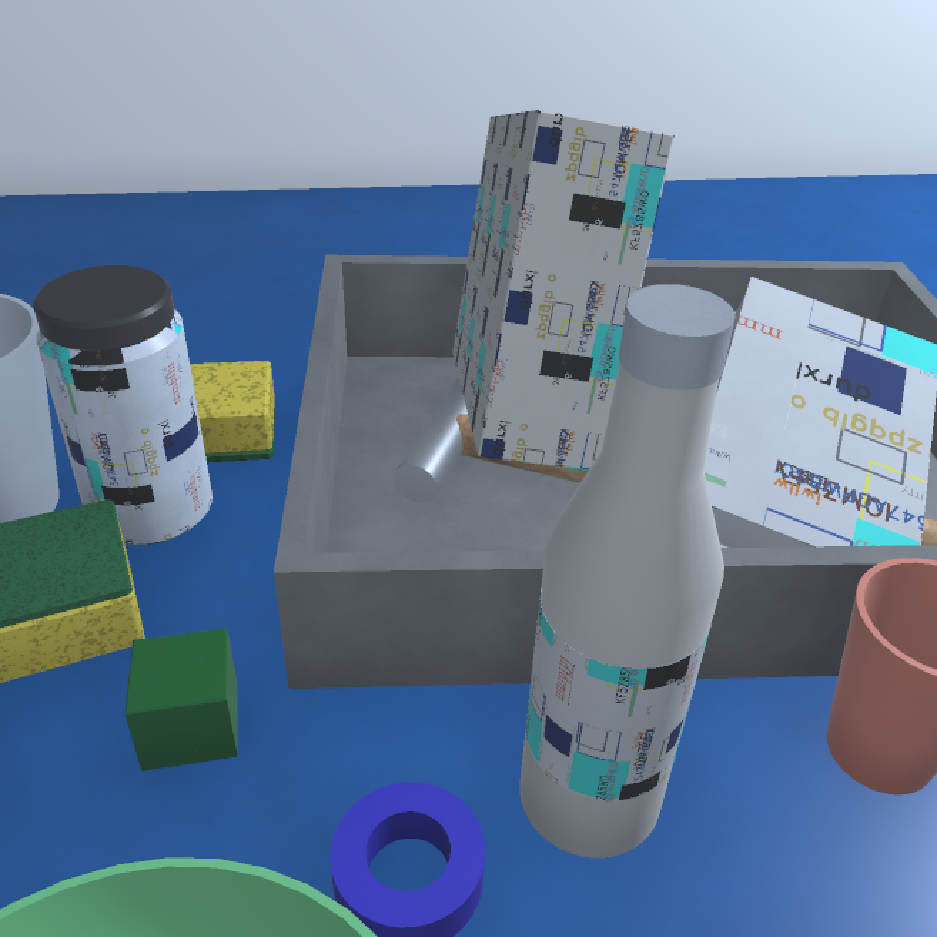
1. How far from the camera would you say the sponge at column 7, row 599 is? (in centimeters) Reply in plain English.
Maybe 42 cm.
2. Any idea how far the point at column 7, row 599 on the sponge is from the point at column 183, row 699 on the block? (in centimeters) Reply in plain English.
About 10.3 cm, straight-line.
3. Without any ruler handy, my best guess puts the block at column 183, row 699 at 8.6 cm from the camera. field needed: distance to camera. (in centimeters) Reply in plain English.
38.2 cm, roughly.
